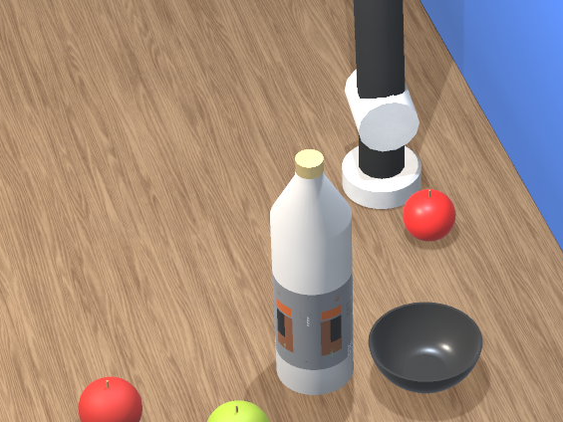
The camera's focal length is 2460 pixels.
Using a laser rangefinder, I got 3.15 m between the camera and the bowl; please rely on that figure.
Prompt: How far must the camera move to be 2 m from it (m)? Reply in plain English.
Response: That comes to 1.15 m.

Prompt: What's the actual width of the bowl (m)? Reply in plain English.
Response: 0.14 m

